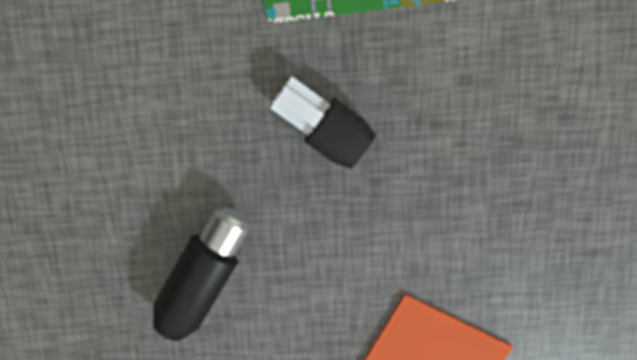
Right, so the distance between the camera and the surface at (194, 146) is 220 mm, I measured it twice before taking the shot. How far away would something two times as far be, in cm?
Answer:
44
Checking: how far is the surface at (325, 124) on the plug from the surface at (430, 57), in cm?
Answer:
4.2
